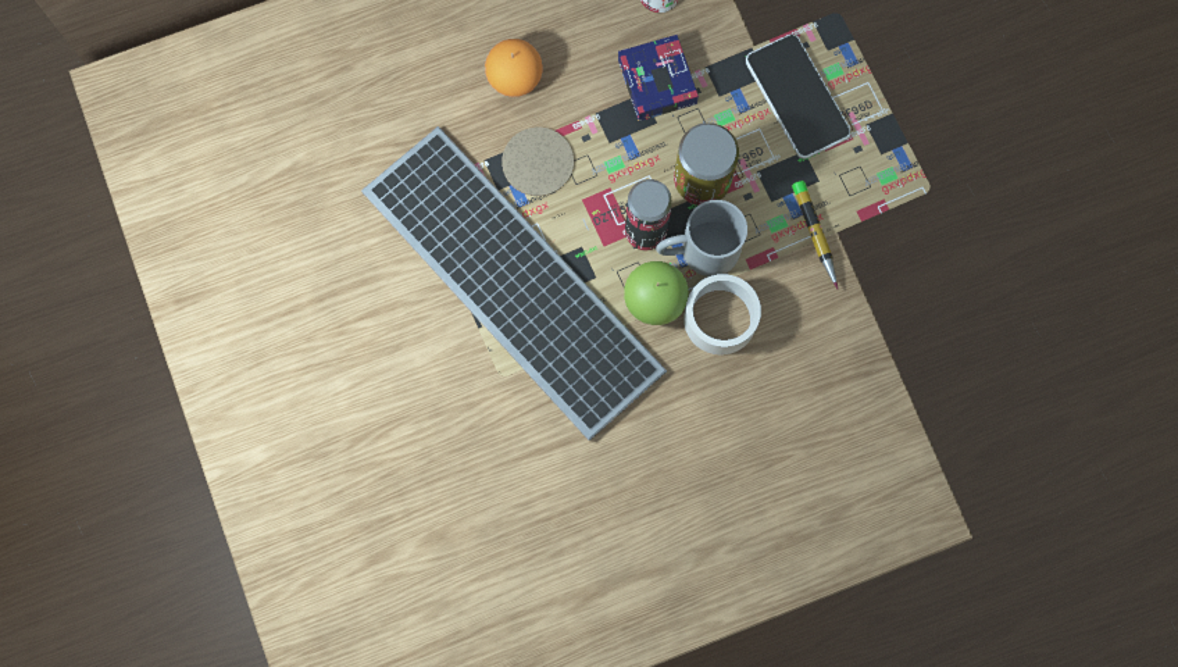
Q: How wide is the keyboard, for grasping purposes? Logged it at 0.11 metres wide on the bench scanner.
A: 0.11 metres
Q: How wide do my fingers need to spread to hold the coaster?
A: 0.08 metres
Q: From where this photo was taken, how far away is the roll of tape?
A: 1.67 metres
